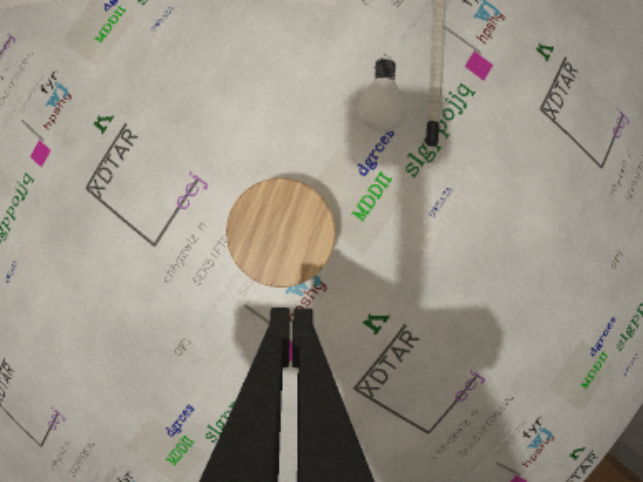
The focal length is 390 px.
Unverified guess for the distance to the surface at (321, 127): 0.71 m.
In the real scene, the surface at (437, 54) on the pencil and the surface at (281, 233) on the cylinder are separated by 0.14 m, point to point.
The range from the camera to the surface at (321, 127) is 0.218 m.
